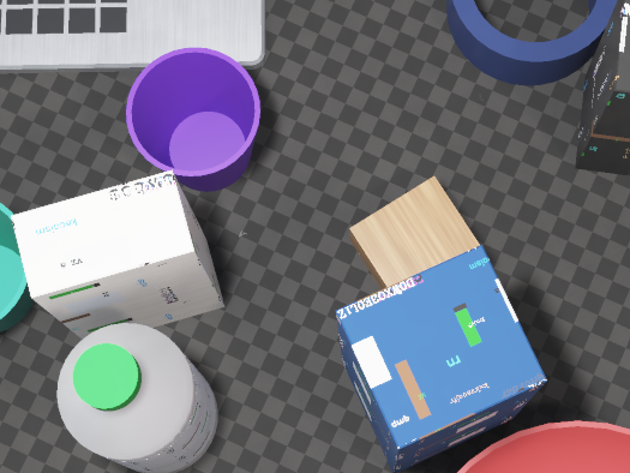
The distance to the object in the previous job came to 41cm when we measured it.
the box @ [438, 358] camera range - 76.4cm
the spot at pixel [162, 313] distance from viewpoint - 93.6cm
